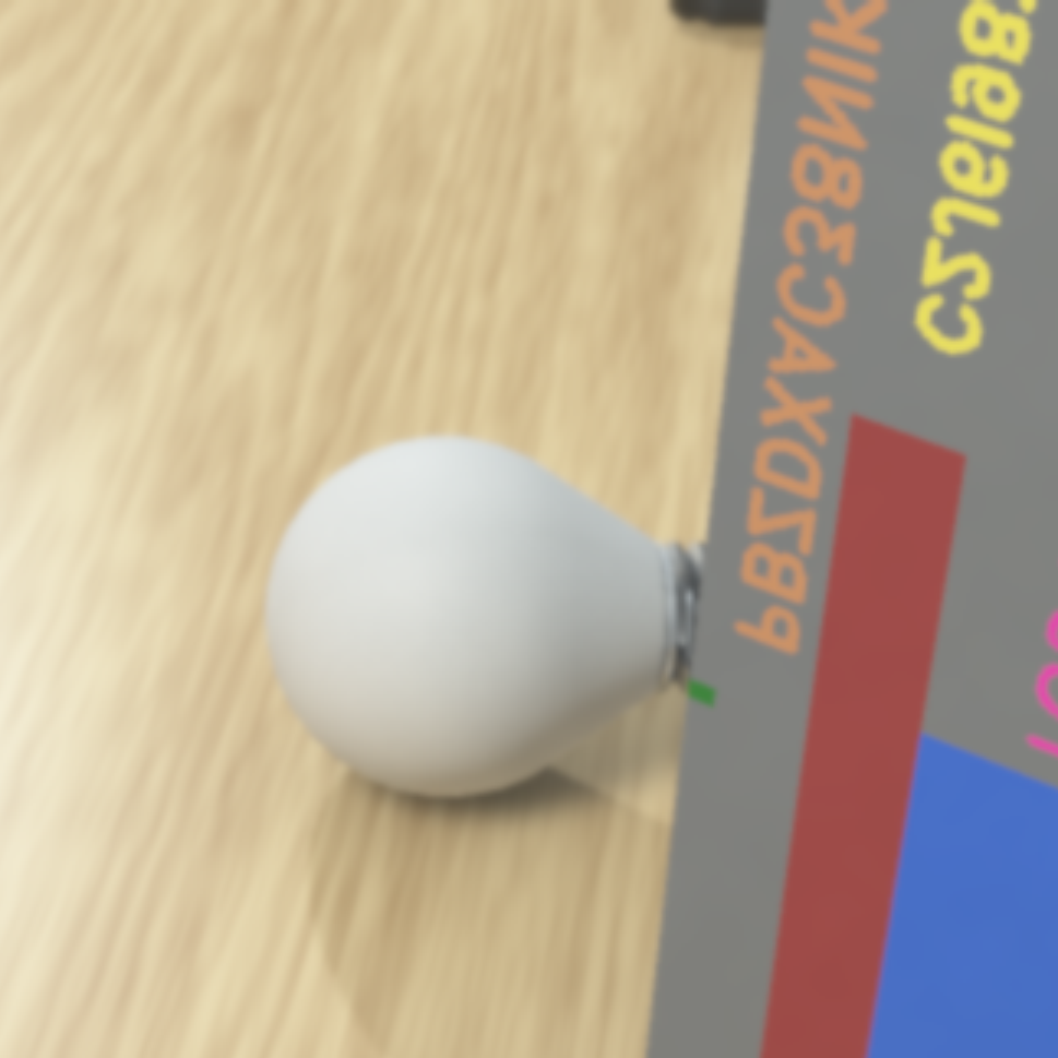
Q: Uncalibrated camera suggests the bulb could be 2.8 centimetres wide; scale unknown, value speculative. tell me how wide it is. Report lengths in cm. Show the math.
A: Depth ≈ 27.9 cm
Endpoints: (286, 540), (631, 706)
Size in pixels = √((631 - 286)² + (706 - 540)²) = 383 px
Focal length ≈ 3230 px
Actual size = depth × size in pixels / focal length = 27.9 × 383 / 3230 = 3.3 cm
